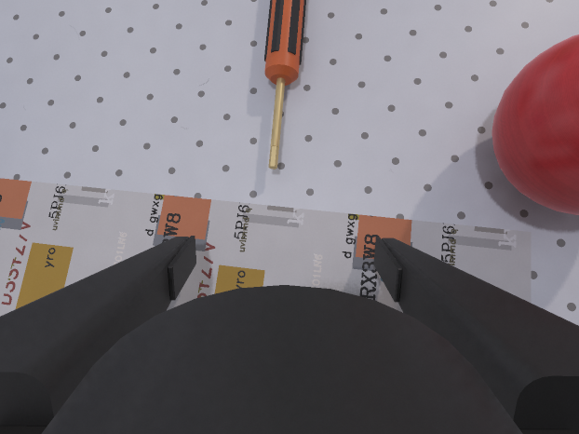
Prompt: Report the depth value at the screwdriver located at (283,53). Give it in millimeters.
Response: 178

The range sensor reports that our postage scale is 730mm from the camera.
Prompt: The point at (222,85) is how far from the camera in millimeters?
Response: 196

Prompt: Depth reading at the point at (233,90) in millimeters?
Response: 195

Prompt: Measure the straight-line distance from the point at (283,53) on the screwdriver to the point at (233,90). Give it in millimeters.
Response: 33

